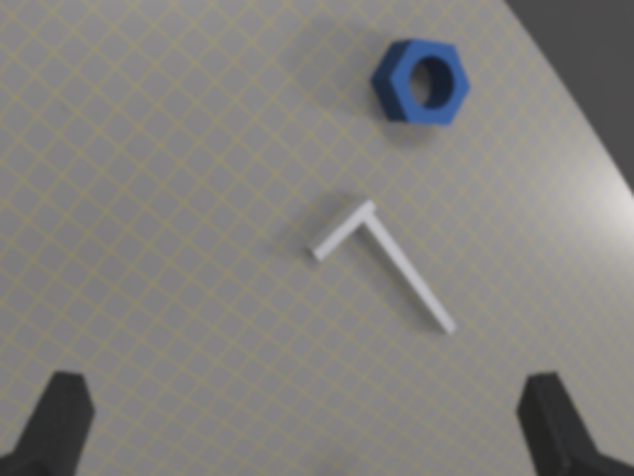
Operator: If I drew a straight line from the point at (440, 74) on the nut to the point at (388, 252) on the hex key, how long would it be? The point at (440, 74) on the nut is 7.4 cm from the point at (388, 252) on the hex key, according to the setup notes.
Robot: 7.4 cm
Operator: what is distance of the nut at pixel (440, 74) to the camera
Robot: approximately 22.6 cm
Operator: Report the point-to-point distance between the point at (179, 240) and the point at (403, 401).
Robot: approximately 12.8 cm
